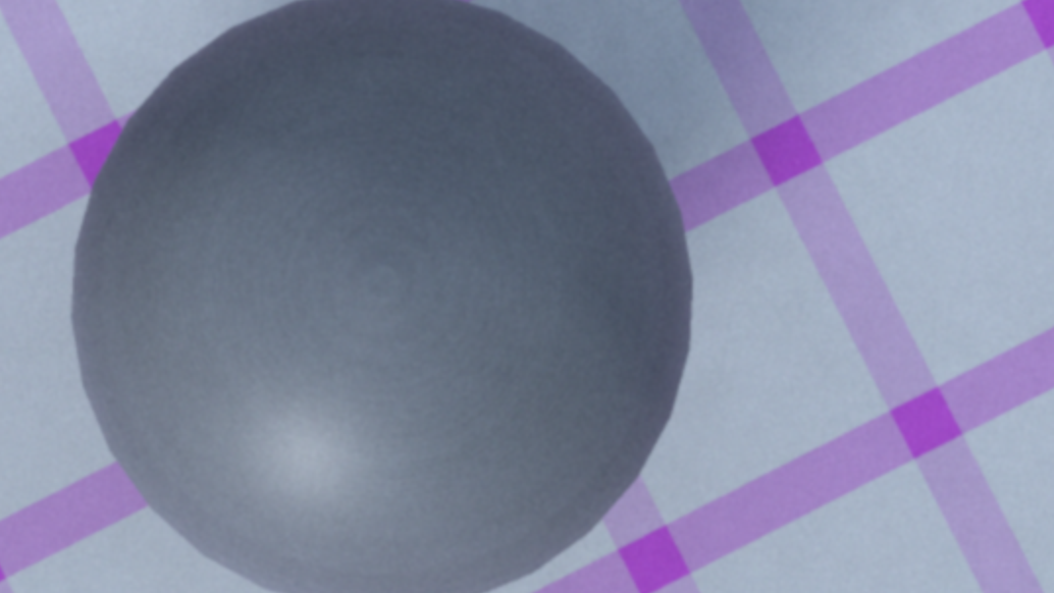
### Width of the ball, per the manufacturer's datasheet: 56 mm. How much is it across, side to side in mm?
According to the information above, 56 mm.

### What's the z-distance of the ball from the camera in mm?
The camera is 751 mm from the ball.

